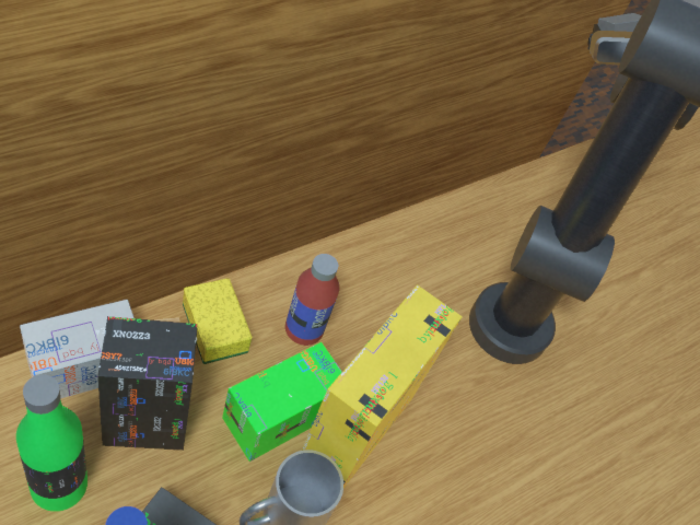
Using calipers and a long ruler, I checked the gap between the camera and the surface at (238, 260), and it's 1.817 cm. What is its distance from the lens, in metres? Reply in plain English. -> I think there's been a mix-up: it looks like 1.817 meters, not 1.817 cm.
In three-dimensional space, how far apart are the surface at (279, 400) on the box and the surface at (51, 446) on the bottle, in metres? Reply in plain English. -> Roughly 0.255 meters.
